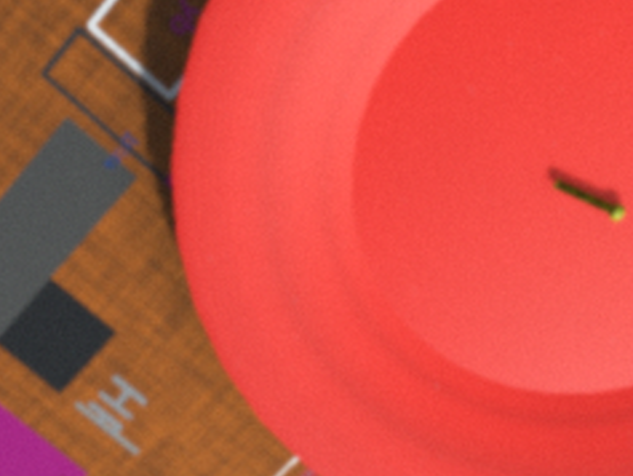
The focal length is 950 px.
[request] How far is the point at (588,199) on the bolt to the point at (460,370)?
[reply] Approx. 6.2 centimeters.
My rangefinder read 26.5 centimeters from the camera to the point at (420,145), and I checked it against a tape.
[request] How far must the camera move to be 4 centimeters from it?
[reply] 22.5 centimeters.
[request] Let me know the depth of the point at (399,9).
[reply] Approx. 25.3 centimeters.
